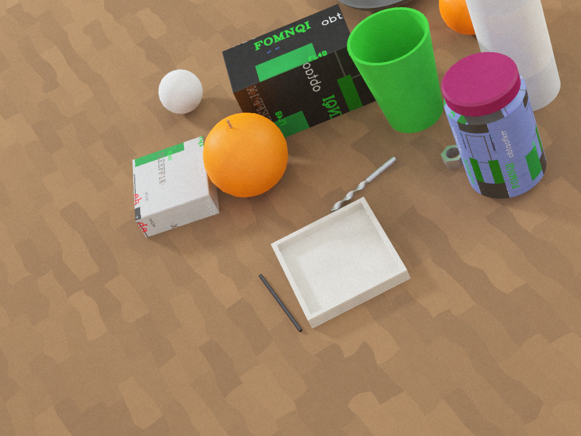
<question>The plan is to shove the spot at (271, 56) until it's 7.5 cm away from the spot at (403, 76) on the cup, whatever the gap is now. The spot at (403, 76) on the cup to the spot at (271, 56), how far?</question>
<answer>about 14.5 cm</answer>
